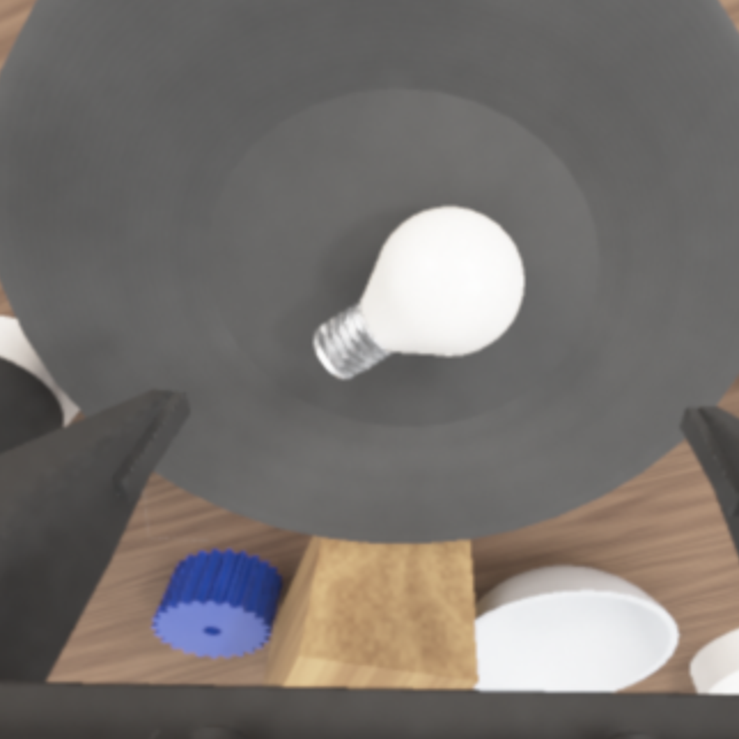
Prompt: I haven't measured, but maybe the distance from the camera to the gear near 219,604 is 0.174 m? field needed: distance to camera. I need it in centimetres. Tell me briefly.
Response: Somewhere near 23.9cm.

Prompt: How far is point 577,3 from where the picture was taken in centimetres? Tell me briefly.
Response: Roughly 8.8cm.

